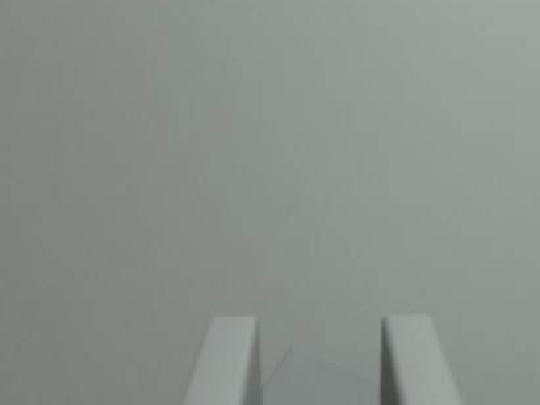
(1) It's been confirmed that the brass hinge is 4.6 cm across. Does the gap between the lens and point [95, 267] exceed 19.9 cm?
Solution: yep
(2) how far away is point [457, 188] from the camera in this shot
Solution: 26.7 cm
